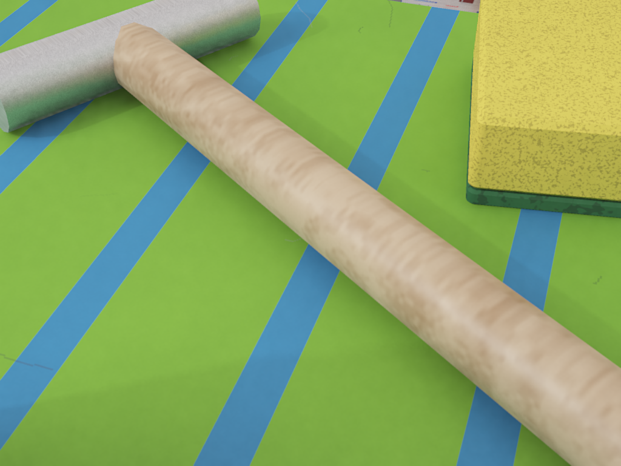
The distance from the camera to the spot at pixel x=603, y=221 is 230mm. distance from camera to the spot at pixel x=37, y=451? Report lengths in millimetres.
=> 178mm.
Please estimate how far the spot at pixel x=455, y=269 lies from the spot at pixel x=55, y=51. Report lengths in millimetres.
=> 152mm.
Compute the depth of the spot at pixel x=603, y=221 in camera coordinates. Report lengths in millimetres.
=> 230mm.
